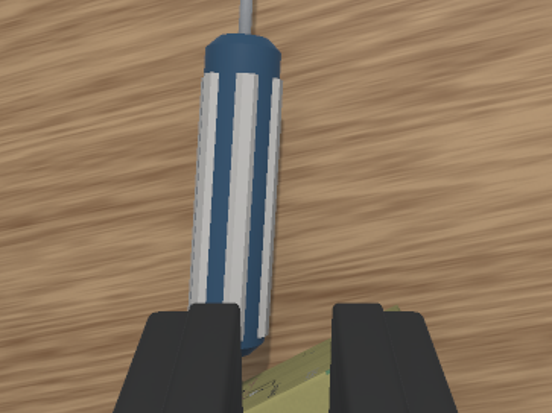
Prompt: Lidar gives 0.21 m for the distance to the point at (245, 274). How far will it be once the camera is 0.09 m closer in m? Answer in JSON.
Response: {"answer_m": 0.12}

